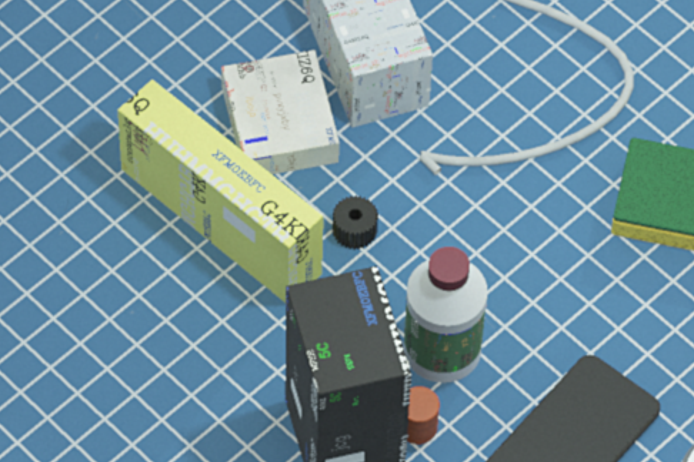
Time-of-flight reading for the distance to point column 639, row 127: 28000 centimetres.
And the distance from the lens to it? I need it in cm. Roughly 287 centimetres. The 28000 centimetres figure must have the wrong number or unit.
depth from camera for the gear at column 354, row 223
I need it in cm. about 279 centimetres
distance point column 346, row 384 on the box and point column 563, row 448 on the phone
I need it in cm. about 23 centimetres
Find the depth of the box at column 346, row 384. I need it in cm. about 255 centimetres
